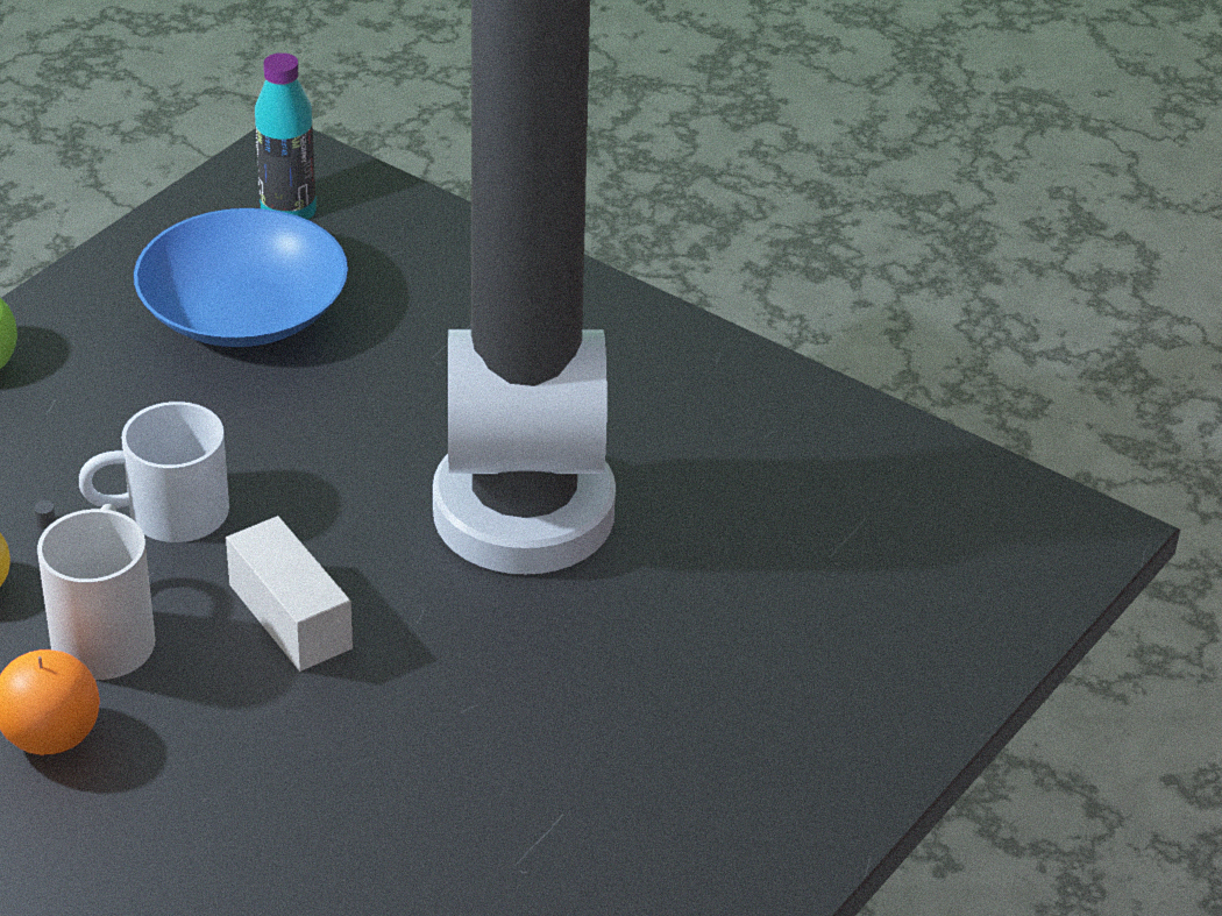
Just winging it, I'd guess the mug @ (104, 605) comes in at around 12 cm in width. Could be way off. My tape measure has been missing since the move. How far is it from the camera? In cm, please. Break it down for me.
True size ~ 7.6 cm
Edges: (44, 600), (149, 585)
Size in pixels = sqrt((149 - 44)**2 + (600 - 585)**2) = 106 px
Focal length ~ 2720 px
Depth = focal length * true size / size in pixels = 2720 * 7.6 / 106 = 195.0 cm
